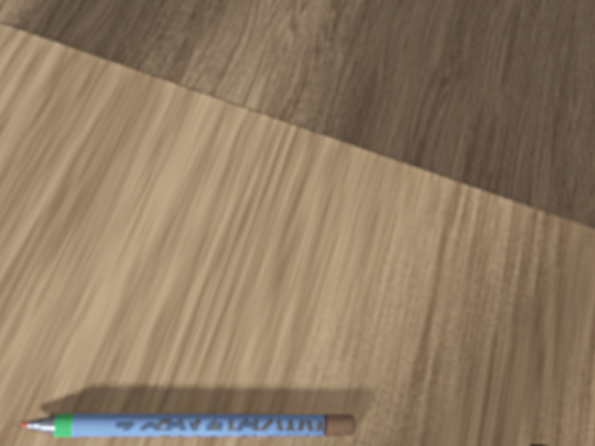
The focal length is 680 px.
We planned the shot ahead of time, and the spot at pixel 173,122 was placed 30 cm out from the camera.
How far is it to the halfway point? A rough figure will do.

15 cm

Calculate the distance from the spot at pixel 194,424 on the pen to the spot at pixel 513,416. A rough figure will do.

Approximately 13 cm

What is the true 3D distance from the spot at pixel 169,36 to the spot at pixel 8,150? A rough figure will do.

Approximately 73 cm

